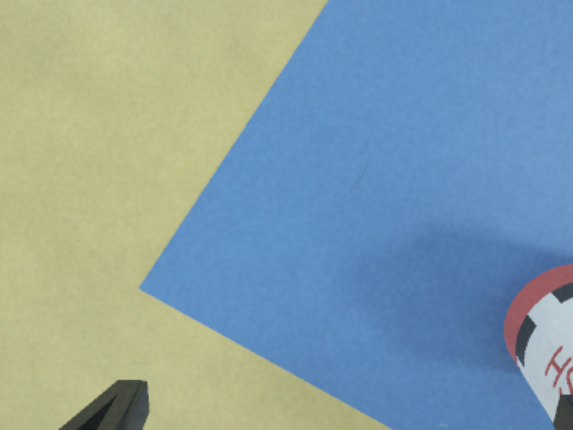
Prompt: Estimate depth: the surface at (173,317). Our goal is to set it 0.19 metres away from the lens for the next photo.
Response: 0.262 metres

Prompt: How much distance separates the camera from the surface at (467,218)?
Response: 0.243 metres

